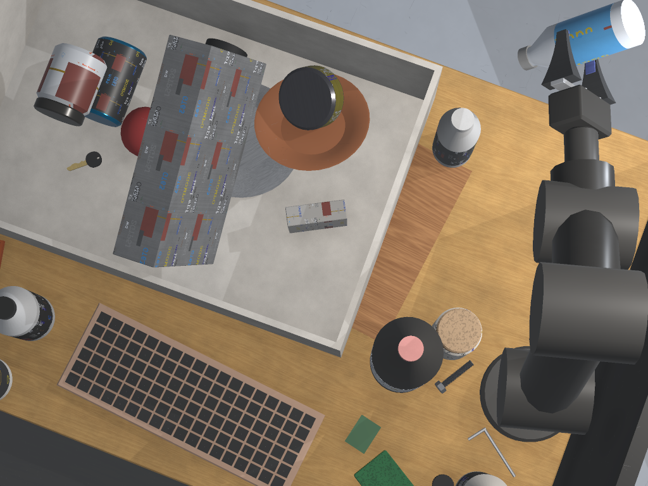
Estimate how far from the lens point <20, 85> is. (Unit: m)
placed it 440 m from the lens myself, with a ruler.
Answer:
Roughly 1.93 m. The 440 m figure must have the wrong number or unit.
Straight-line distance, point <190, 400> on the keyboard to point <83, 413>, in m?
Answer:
0.15 m
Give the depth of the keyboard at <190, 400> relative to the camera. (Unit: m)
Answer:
1.85 m
